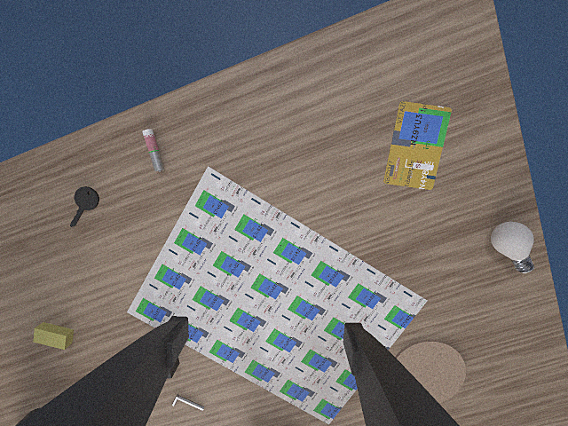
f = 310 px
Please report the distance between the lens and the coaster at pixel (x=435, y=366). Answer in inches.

15 inches

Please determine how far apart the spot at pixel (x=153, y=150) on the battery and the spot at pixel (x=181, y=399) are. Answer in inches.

12 inches

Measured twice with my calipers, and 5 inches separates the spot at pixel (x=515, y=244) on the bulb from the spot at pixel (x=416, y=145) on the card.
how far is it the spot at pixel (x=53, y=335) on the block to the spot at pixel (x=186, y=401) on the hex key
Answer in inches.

7 inches

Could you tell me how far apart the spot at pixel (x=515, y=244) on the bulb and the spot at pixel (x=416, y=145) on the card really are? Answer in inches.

5 inches

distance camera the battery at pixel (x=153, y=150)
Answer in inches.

12 inches

